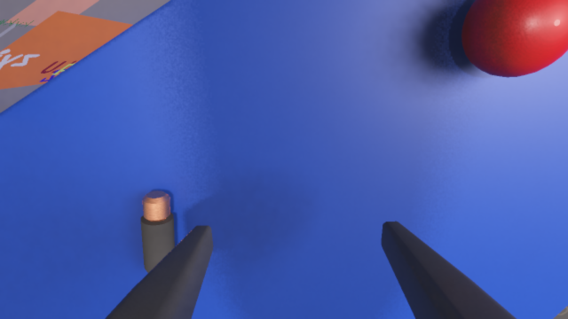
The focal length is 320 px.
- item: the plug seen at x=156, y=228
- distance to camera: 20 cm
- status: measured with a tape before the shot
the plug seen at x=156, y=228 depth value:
20 cm.
